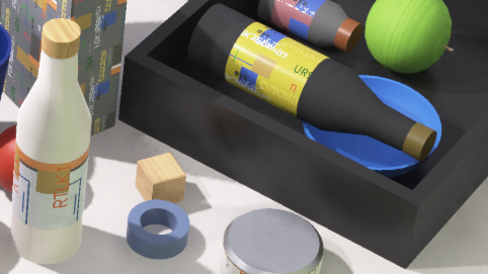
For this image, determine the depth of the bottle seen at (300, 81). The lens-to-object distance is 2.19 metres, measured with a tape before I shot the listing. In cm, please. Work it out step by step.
Distance from the camera = 219.0 cm, as given
There's nothing to calculate: the depth is 219.0 cm.
